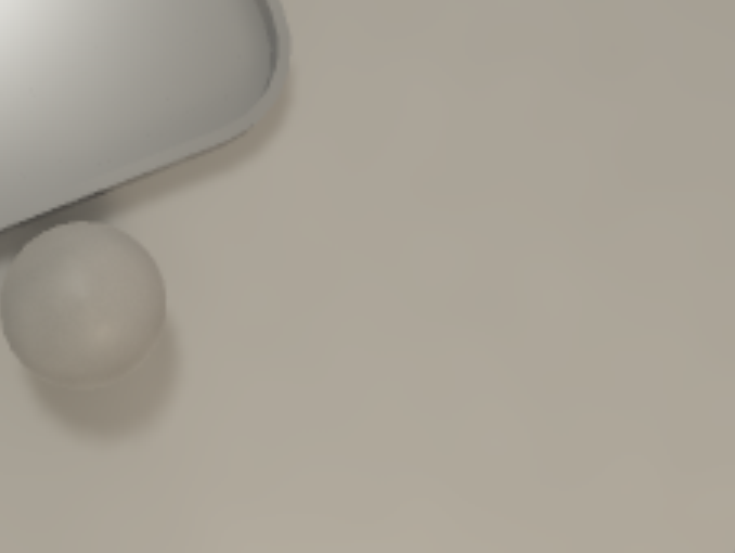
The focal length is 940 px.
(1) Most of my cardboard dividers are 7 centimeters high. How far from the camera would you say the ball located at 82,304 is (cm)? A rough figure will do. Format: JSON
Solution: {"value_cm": 28}
